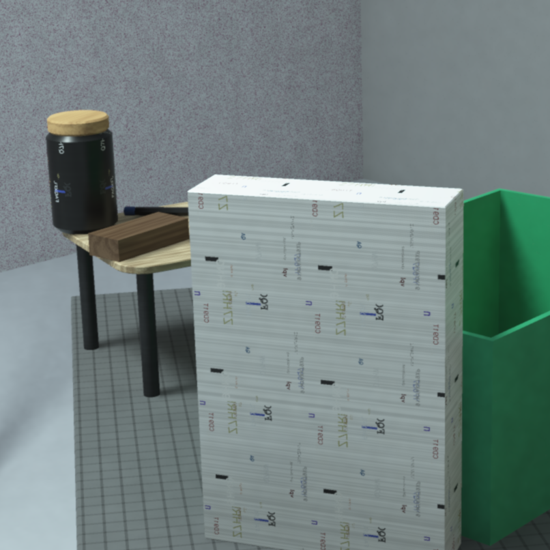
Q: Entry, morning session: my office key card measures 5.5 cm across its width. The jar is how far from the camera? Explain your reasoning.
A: Actual size ~ 6.8 cm
Edges: (48, 174), (114, 169)
Size in the image = sqrt((114 - 48)**2 + (174 - 169)**2) = 66 px
Focal length ~ 1520 px
Depth = focal length * actual size / size in the image = 1520 * 6.8 / 66 = 156.6 cm
